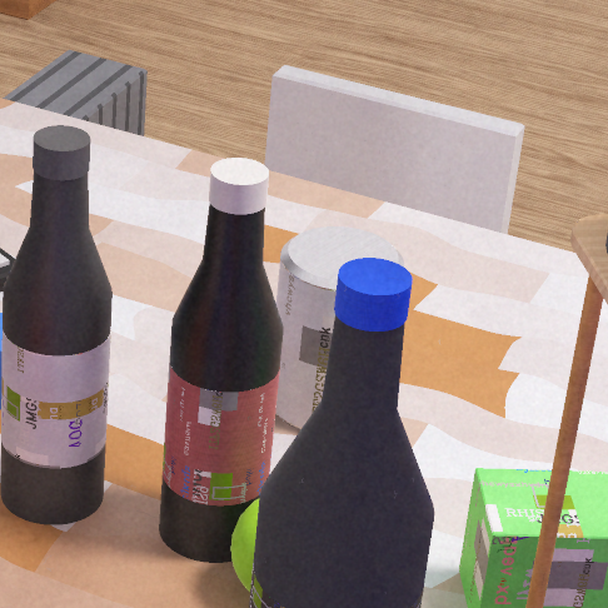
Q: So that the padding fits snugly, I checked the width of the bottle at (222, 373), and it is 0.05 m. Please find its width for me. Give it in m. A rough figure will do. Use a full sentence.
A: The width across the bottle at (222, 373) works out to 0.05 m.
